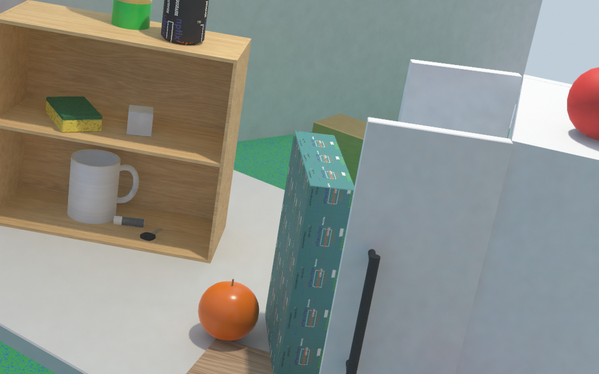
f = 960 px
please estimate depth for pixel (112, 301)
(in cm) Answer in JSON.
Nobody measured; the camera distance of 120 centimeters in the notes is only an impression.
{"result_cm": 138}
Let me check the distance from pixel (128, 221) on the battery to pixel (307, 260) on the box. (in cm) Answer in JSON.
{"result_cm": 53}
